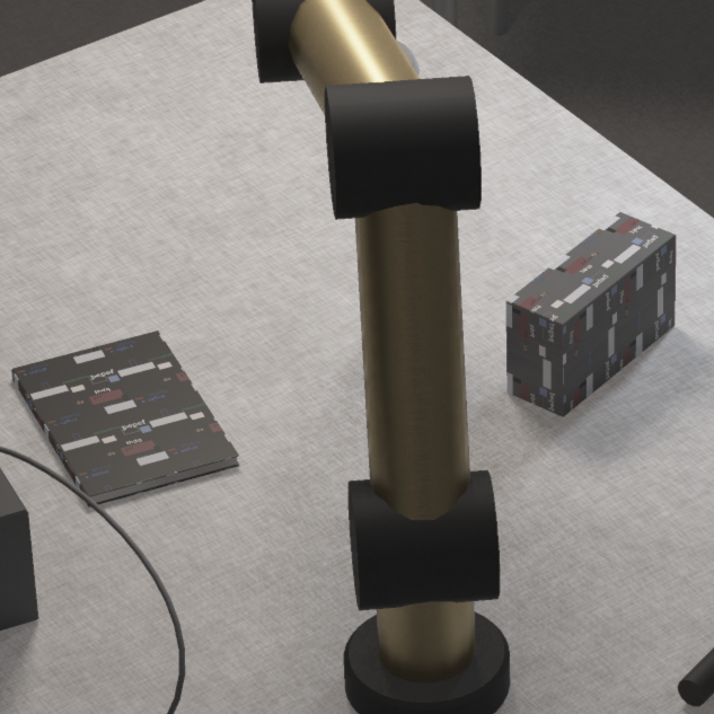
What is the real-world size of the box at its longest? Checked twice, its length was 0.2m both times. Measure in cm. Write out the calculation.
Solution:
Physical size ≈ 20.0 cm (from the question)
So the length is 20.0 cm.
